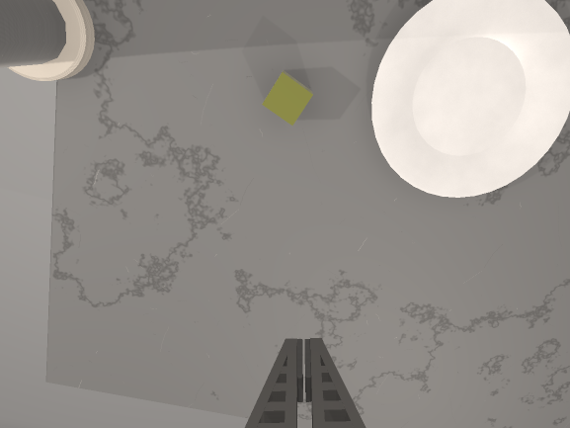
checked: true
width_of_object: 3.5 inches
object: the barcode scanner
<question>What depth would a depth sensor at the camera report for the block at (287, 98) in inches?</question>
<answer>14.6 inches.</answer>
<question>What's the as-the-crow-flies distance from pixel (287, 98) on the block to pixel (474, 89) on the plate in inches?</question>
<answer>7.2 inches.</answer>
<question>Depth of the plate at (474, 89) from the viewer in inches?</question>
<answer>15.4 inches.</answer>
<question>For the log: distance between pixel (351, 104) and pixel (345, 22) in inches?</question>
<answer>2.8 inches.</answer>
